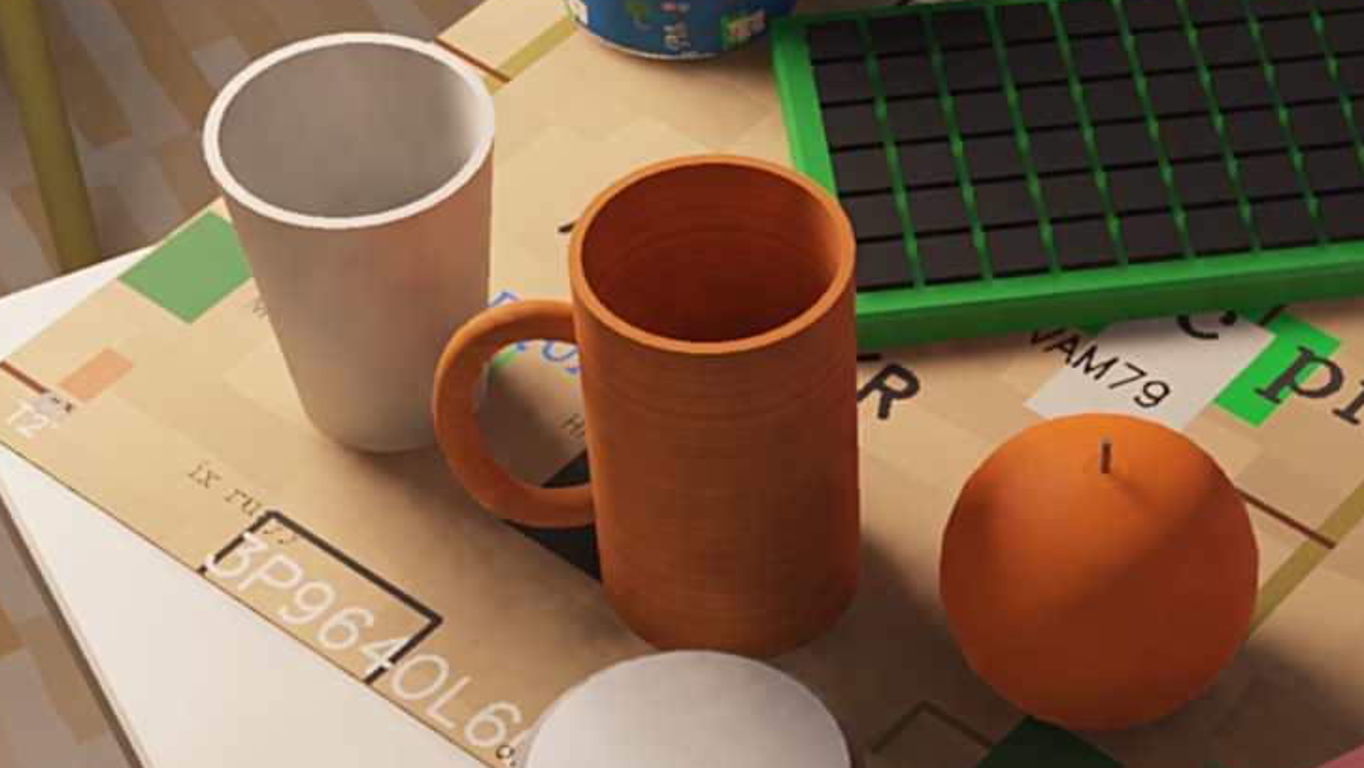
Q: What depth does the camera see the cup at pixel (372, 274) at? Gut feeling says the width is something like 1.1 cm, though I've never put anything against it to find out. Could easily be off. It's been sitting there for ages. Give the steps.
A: Real size ≈ 6.2 cm
Endpoints: (240, 243), (489, 243)
Apparent size = 489 - 240 = 249 px
Focal length ≈ 3510 px
Distance from the camera = focal length · real size / apparent size = 3510 · 6.2 / 249 = 87.4 cm
